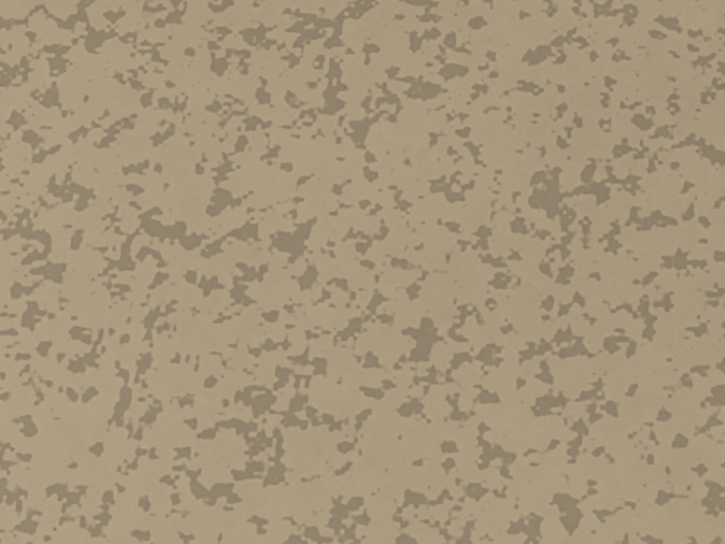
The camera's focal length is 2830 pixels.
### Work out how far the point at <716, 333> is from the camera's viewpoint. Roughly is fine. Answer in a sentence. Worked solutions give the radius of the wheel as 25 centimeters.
It's 33 centimeters away.

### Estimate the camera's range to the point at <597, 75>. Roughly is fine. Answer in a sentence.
The depth is 35 centimeters.

